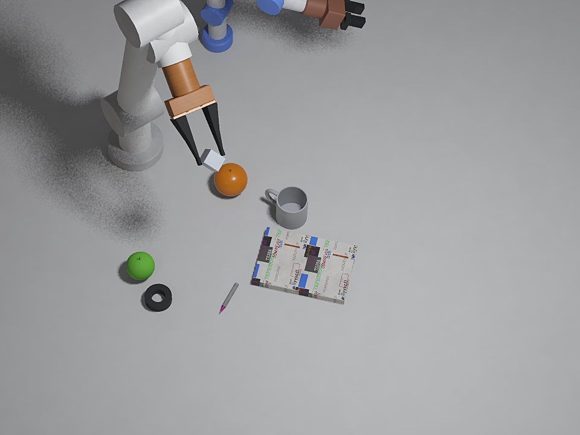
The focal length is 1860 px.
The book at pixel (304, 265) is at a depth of 13.9 feet.
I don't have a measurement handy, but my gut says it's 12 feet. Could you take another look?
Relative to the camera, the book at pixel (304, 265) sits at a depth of 13.9 feet.
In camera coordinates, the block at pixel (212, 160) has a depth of 13 feet.
